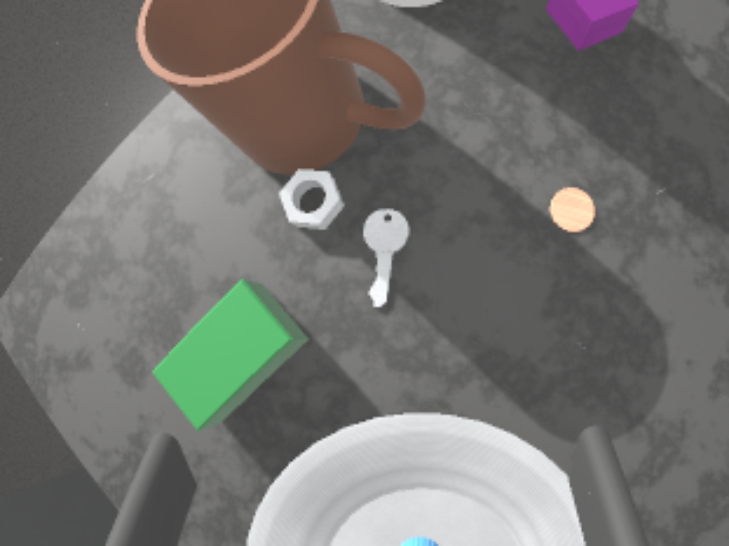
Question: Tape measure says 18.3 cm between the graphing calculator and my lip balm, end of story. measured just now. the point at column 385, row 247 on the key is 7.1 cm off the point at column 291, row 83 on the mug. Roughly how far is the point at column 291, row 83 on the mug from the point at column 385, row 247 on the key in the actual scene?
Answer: 7.1 cm.

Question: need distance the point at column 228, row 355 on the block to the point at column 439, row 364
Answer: 7.1 cm.

